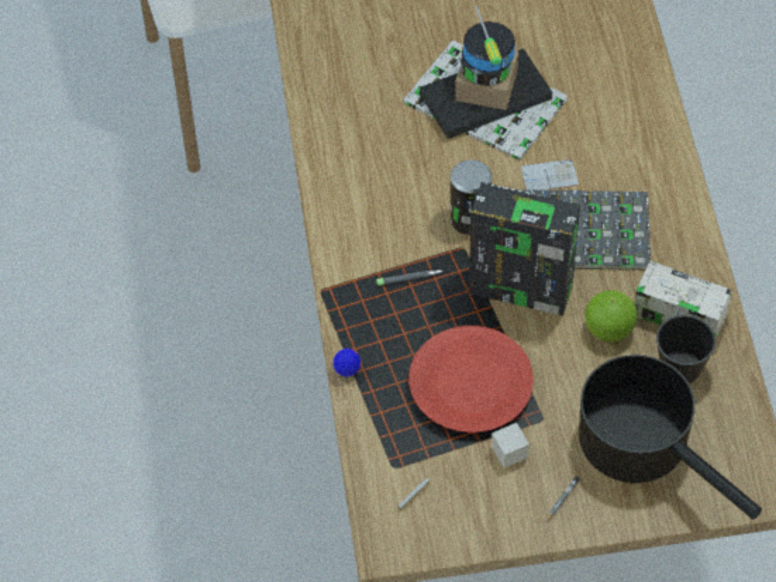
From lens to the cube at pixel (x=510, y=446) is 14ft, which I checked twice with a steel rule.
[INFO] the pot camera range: 14ft
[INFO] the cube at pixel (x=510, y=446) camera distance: 14ft
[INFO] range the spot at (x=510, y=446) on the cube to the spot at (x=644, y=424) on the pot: 1ft
